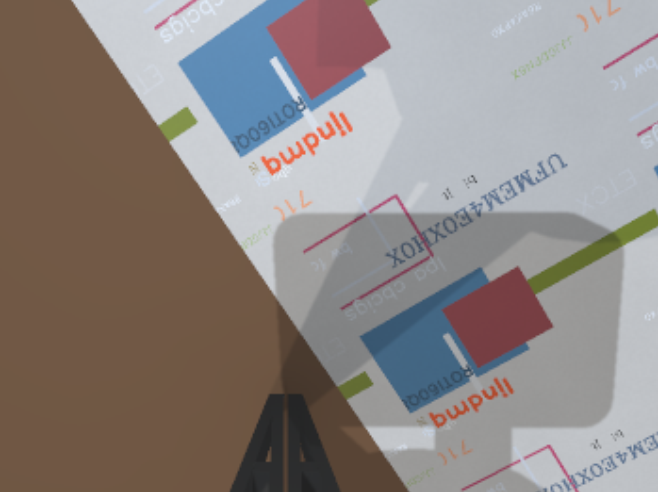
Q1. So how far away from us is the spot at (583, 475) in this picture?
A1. The camera is separated from the spot at (583, 475) by 0.131 m.

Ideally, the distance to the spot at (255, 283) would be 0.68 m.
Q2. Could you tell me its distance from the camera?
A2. The distance between the lens and the spot at (255, 283) is 0.117 m.

